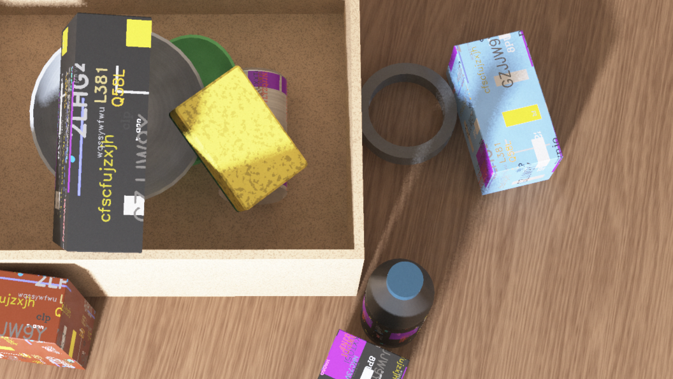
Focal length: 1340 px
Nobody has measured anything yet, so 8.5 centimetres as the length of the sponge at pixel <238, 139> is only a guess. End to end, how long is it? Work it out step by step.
Depth ≈ 120.5 cm
Edge pixels: (202, 89), (274, 190)
Apparent size = √((274 - 202)² + (190 - 89)²) = 124 px
Physical size = depth · apparent size / focal length = 120.5 · 124 / 1340 = 11.2 cm
